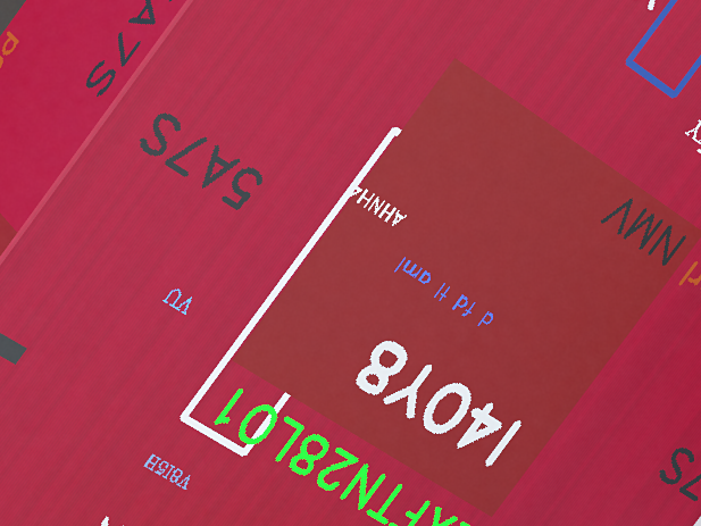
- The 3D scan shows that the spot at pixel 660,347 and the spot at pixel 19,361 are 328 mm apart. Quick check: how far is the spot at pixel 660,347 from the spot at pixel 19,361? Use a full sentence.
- A straight line from the spot at pixel 660,347 to the spot at pixel 19,361 would be 328 mm long.
